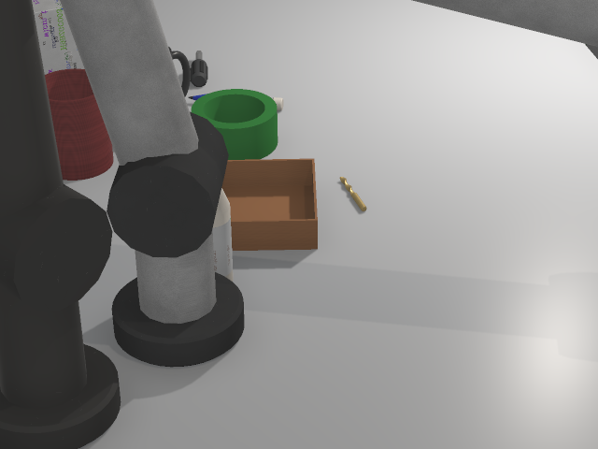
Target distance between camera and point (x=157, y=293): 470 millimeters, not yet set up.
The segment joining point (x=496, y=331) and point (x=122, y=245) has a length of 426 millimeters.
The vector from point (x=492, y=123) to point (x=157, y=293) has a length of 607 millimeters.
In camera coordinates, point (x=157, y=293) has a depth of 1374 millimeters.
